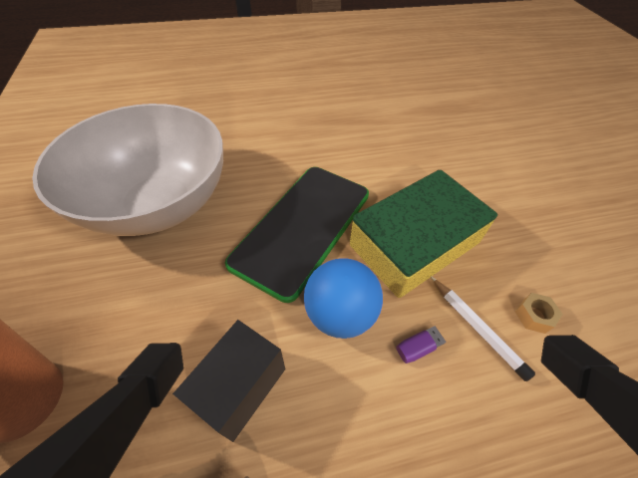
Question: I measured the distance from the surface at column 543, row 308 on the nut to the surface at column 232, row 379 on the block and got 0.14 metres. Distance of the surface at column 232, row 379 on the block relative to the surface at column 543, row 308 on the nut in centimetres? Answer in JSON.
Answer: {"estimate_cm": 14}

